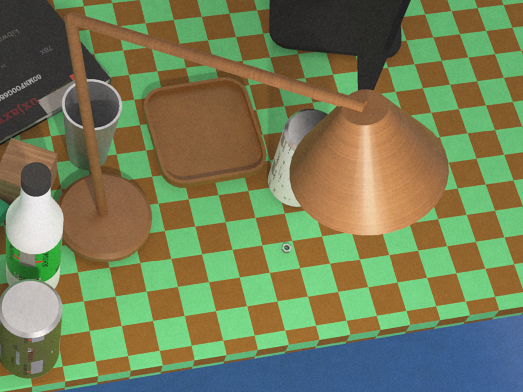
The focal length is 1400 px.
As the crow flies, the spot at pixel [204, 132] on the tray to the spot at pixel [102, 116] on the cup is 0.14 metres.
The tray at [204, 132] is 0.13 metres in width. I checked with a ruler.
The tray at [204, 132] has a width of 0.13 metres.
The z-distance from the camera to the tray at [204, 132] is 1.66 metres.
